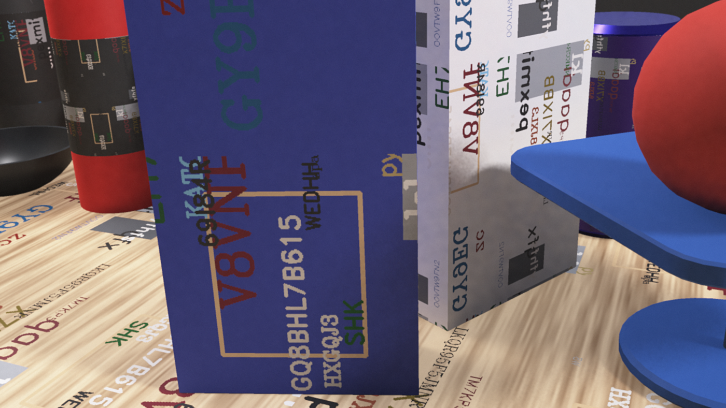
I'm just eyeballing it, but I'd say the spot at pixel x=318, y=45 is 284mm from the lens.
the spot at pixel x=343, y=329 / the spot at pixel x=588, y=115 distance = 206mm.
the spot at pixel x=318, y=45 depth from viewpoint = 258mm.
